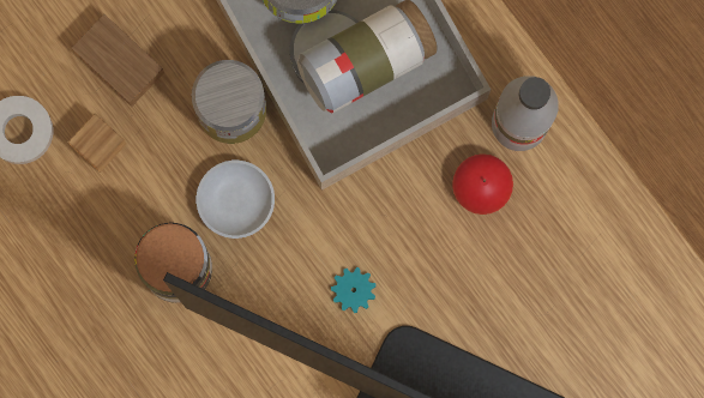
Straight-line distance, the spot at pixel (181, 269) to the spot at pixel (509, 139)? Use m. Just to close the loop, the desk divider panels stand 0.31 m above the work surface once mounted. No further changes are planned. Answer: 0.37 meters.
